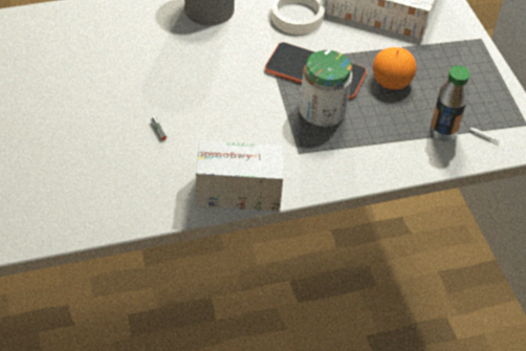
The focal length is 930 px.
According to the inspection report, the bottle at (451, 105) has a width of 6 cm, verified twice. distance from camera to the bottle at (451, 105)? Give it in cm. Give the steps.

Actual size = 6.0 cm (your figure)
Endpoints: (437, 99), (464, 107)
Size in pixels = √((464 − 437)² + (107 − 99)²) = 28 px
Depth = focal length × actual size ÷ size in pixels = 930 × 6.0 ÷ 28 = 199.3 cm
